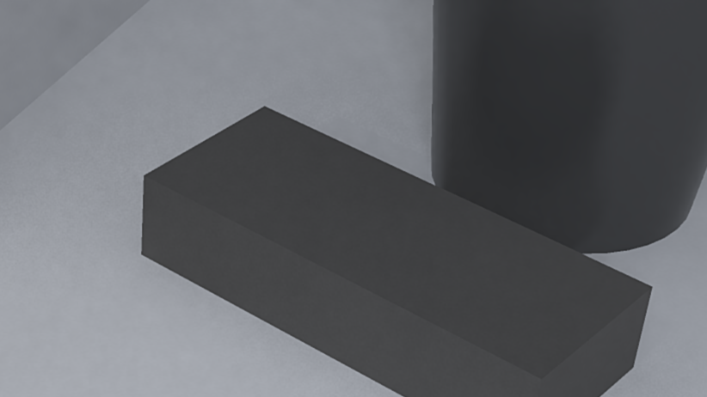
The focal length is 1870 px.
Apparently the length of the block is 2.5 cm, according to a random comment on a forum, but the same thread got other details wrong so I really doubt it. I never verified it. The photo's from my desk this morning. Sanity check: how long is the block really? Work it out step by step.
Depth ≈ 36.1 cm
Edges: (152, 171), (612, 385)
Size in the image = sqrt((612 - 152)^2 + (385 - 171)^2) = 507 px
True size = depth * size in the image / focal length = 36.1 * 507 / 1870 = 9.8 cm
